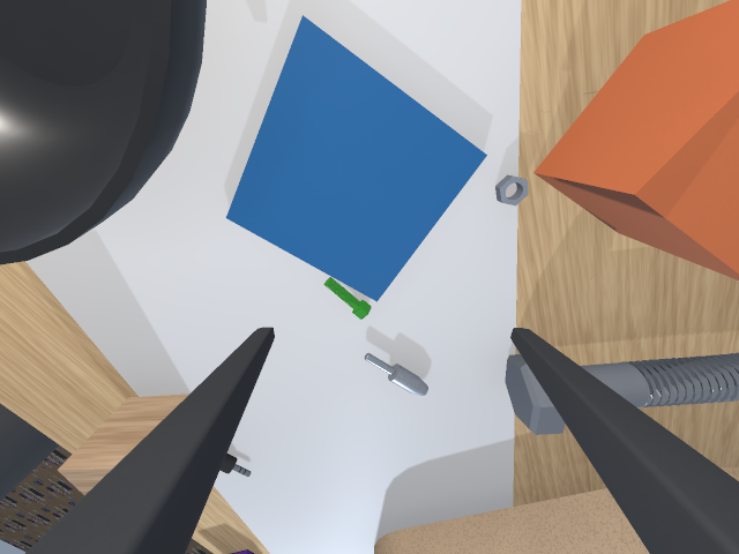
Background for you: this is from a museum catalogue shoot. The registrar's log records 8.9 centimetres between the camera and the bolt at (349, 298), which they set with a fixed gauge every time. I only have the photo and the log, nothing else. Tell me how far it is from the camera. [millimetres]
89

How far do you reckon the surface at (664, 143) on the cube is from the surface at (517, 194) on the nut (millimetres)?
31

